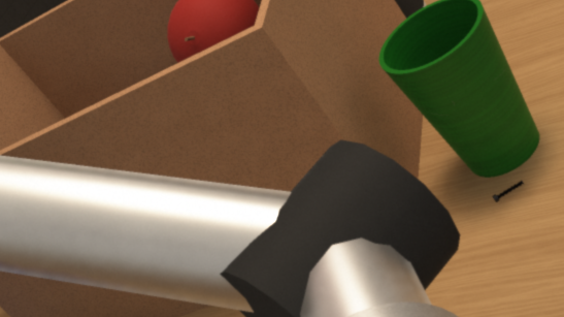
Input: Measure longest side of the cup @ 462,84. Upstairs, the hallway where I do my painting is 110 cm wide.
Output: Around 10.9 cm.
